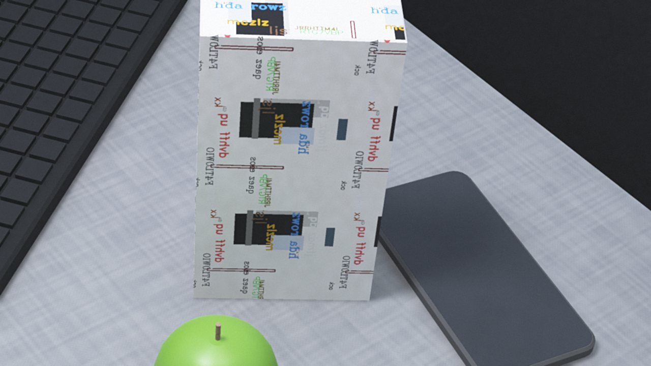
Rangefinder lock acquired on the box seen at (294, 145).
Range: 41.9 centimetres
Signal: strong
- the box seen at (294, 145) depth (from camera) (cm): 41.9
